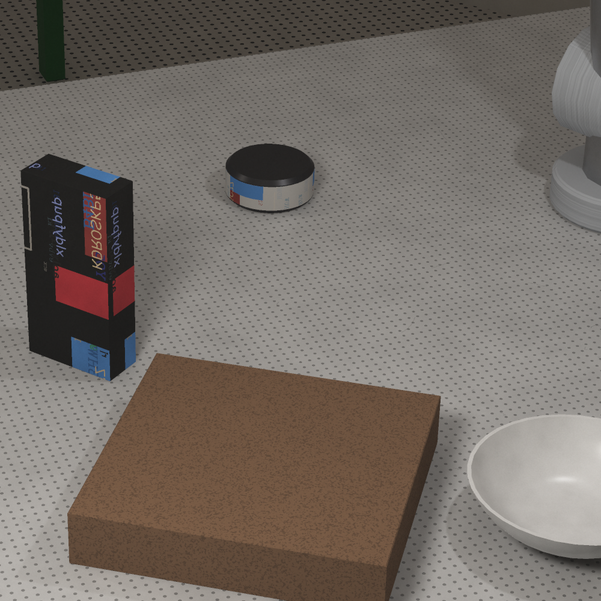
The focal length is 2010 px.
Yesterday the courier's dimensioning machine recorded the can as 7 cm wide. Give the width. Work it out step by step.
True size: about 7.0 cm (from the question)
No estimate is needed, so the answer is 7.0 cm.
